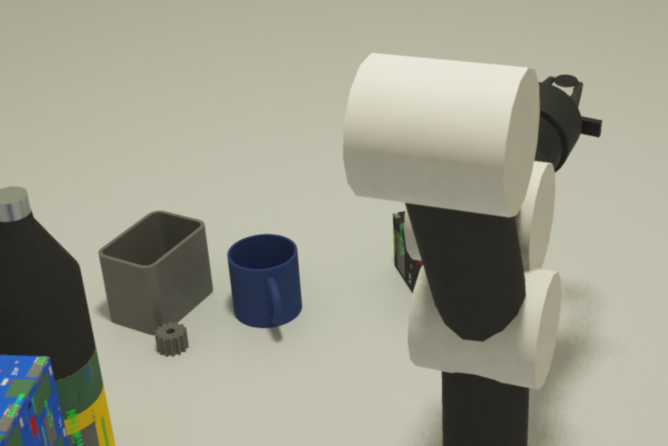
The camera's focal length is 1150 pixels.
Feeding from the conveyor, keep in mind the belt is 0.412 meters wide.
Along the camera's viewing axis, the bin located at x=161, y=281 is 1.248 meters out.
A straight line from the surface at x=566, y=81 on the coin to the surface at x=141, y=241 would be 0.522 meters long.
